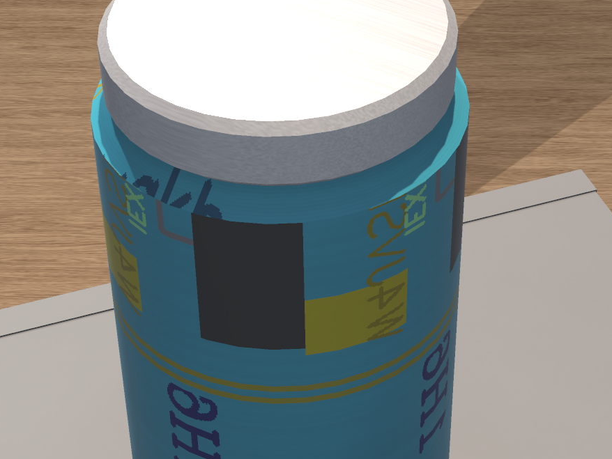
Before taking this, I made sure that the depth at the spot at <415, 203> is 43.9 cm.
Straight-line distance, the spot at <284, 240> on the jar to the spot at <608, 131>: 333.5 cm.
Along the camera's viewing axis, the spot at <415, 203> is 43.9 cm out.
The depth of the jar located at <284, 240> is 42.9 cm.
